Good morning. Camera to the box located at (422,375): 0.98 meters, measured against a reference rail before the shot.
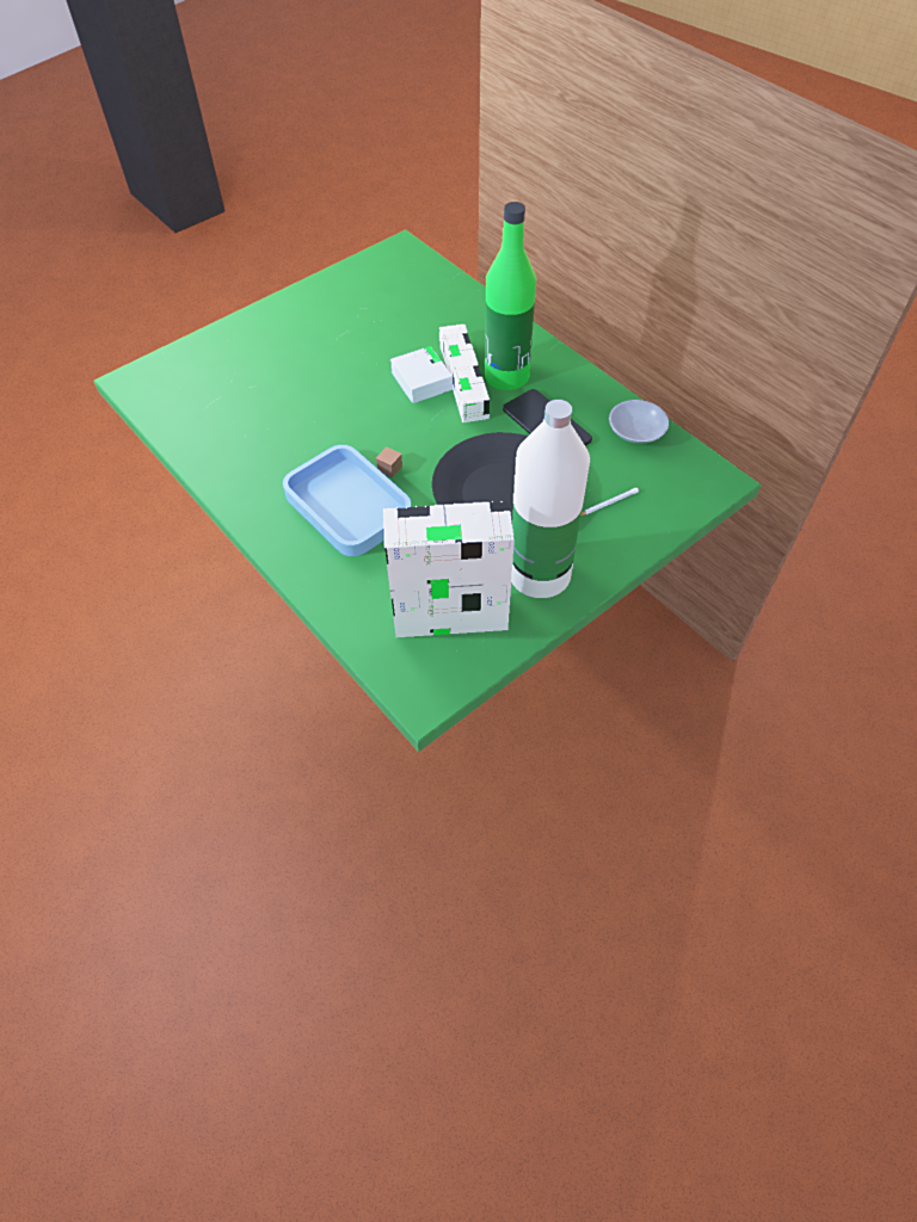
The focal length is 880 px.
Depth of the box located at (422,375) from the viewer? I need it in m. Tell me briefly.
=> 0.98 meters from the camera.
